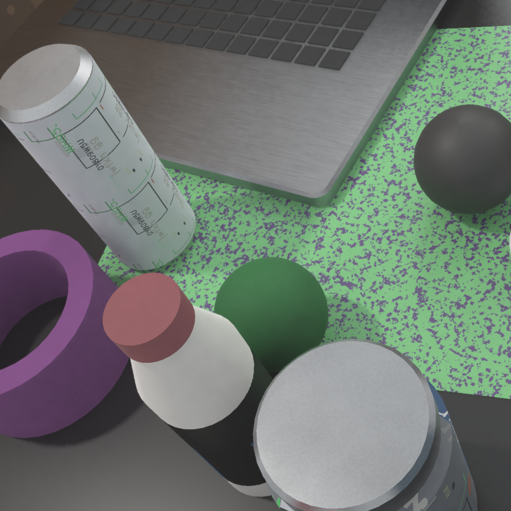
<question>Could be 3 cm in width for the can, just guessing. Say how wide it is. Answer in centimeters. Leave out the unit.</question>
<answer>5.1</answer>
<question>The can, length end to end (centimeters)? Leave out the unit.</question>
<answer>13.7</answer>
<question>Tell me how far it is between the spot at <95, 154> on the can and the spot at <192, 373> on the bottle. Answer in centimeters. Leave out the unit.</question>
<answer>15.4</answer>
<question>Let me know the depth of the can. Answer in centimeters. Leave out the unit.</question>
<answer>39.7</answer>
